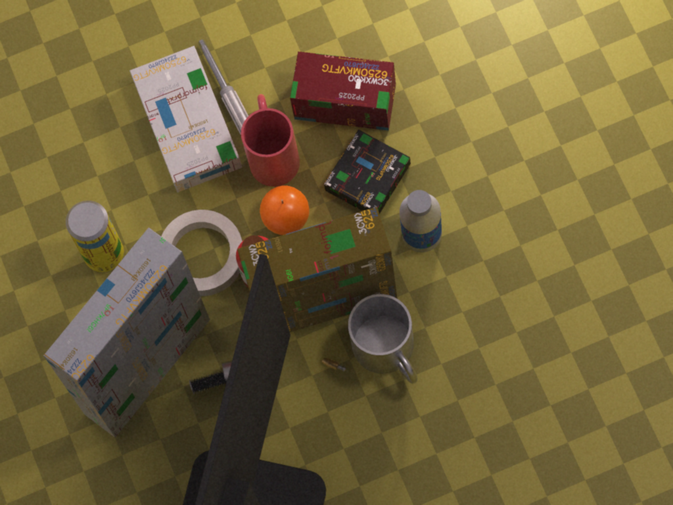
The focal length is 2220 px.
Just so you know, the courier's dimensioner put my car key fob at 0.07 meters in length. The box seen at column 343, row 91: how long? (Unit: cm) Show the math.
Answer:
Depth ≈ 284.1 cm
Opposite edges: (292, 84), (394, 96)
Size in pixels = √((394 - 292)² + (96 - 84)²) = 103 px
True size = depth · size in pixels / focal length = 284.1 · 103 / 2220 = 13.2 cm
